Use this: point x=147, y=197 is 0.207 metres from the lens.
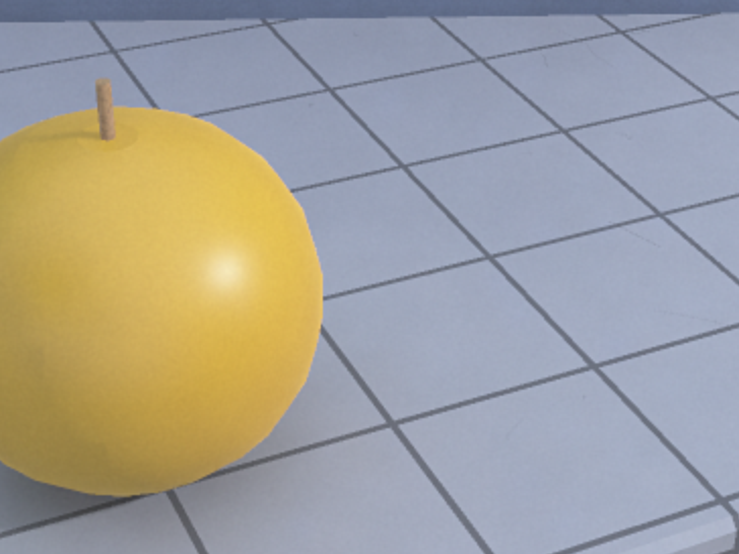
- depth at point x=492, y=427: 0.246 metres
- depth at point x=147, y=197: 0.207 metres
